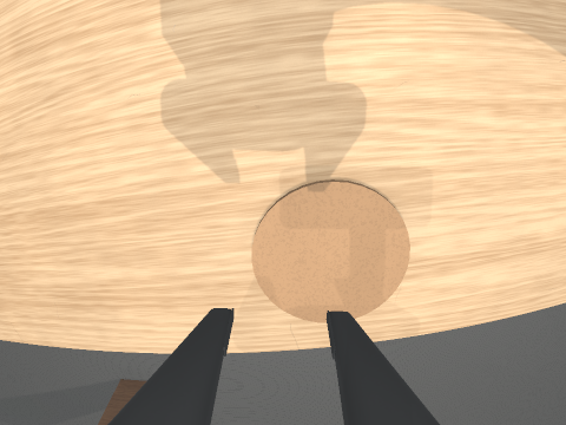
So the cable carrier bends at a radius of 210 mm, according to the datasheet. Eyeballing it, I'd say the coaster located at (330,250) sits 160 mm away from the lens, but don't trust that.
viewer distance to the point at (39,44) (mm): 163
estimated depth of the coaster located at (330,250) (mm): 198
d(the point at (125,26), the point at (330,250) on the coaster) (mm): 169
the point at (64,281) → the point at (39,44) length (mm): 162
